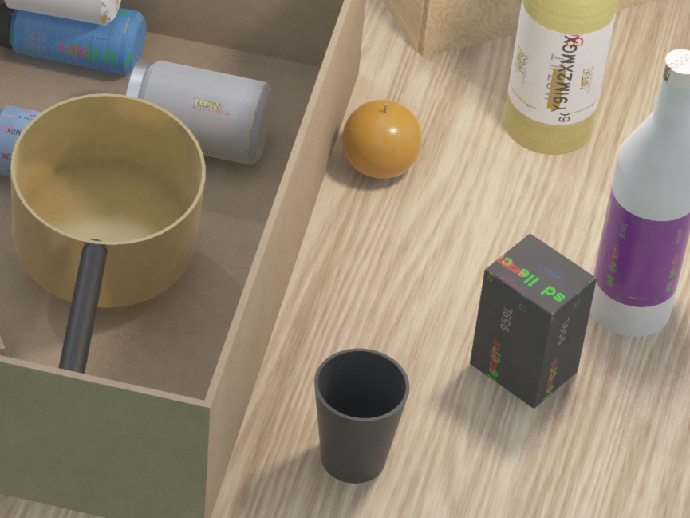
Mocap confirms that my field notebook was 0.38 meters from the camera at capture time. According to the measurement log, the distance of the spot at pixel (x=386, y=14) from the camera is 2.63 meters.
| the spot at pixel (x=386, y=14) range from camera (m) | 2.63 |
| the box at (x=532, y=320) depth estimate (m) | 2.22 |
